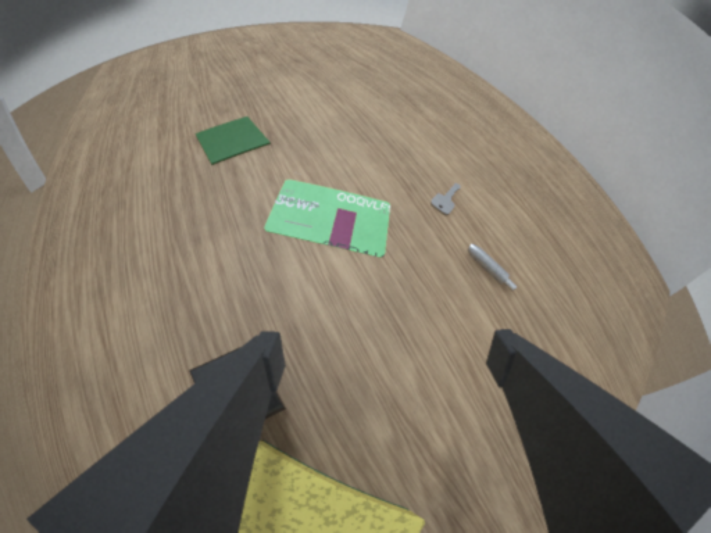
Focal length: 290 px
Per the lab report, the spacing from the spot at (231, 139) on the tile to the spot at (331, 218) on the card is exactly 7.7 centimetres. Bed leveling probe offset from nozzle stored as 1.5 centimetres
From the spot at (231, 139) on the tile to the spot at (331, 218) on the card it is 7.7 centimetres.
